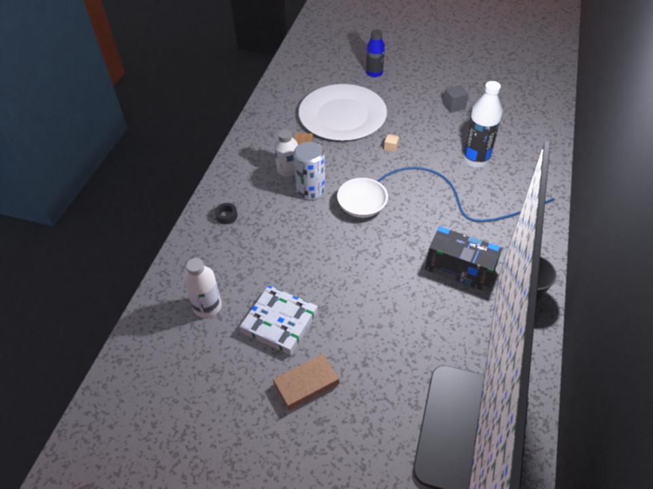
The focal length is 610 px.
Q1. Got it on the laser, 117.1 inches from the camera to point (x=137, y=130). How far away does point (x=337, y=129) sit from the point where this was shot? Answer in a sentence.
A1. The depth is 60.4 inches.

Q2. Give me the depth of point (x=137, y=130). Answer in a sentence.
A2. The camera is 117.1 inches from point (x=137, y=130).

